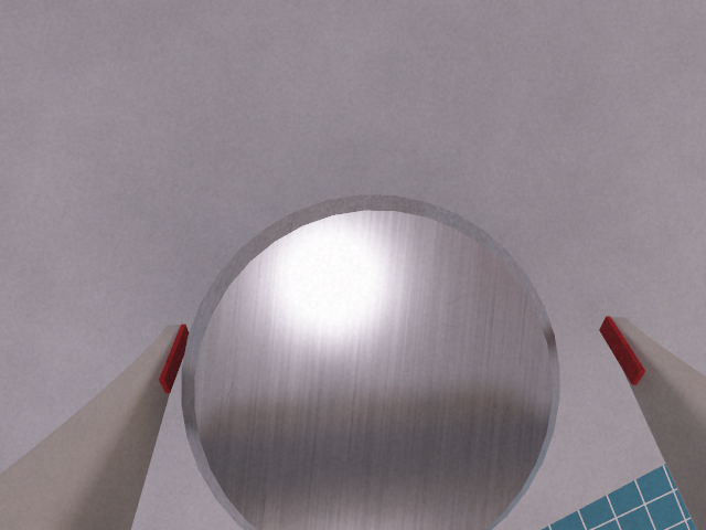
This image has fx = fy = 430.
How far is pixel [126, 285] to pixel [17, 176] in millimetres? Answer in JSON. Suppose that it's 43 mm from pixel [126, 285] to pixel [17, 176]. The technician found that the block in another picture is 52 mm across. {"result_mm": 43}
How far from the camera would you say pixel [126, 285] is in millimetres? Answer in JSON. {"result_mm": 124}
